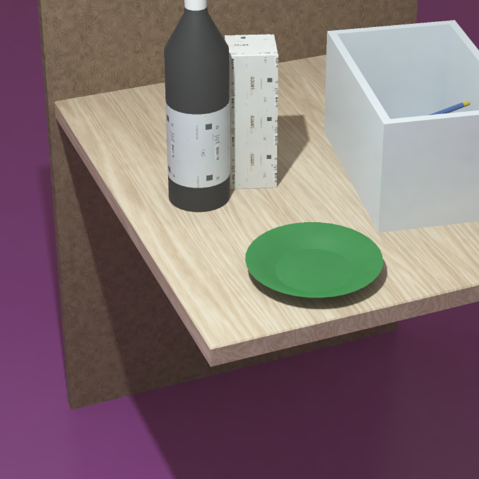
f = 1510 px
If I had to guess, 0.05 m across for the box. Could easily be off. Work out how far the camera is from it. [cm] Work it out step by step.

Real span ≈ 6.6 cm
Opposite edges: (230, 112), (277, 110)
Span in the image = sqrt((277 - 230)^2 + (112 - 110)^2) = 47 px
Depth = focal length * real span / span in the image = 1510 * 6.6 / 47 = 212.0 cm
